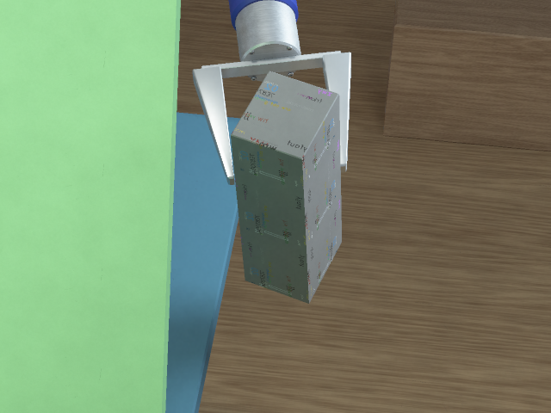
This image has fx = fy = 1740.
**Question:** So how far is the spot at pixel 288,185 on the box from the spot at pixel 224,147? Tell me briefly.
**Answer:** Around 11.8 cm.

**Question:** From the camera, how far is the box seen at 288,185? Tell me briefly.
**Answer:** Its depth is about 140.6 cm.

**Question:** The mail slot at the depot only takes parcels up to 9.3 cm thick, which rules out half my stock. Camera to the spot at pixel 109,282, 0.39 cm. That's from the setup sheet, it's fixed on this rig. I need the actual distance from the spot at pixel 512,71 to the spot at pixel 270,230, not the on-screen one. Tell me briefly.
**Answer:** I get 216.4 cm.

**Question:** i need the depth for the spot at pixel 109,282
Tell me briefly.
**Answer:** About 103.5 cm, going by the photo. Is 0.39 cm a typo?

